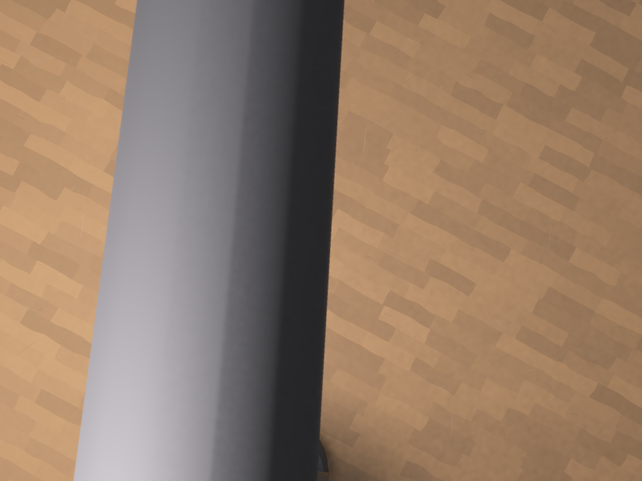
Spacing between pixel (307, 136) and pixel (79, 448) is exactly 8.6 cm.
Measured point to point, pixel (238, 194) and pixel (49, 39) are 60.6 cm apart.
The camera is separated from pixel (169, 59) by 20 cm.
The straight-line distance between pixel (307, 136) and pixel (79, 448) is 8.6 cm.
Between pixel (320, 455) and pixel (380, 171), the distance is 23.8 cm.
